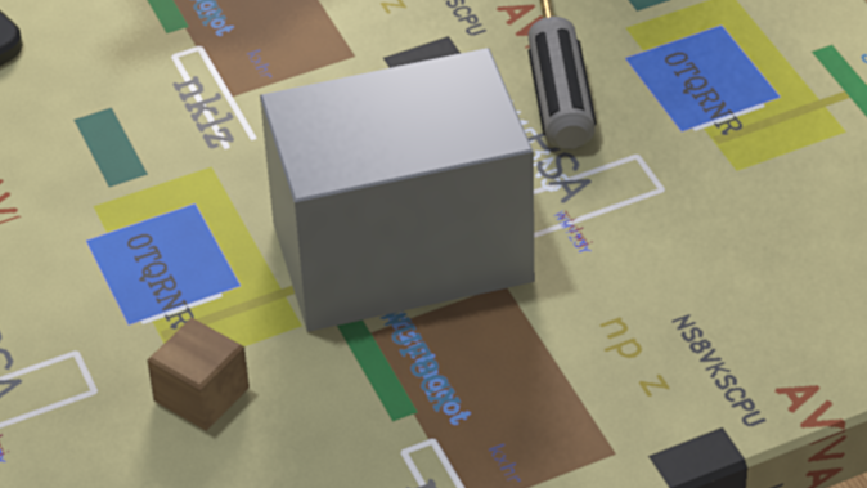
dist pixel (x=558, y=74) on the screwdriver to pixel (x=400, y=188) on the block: 0.111 meters
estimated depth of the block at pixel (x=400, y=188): 0.818 meters
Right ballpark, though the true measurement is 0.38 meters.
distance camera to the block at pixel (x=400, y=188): 0.38 meters
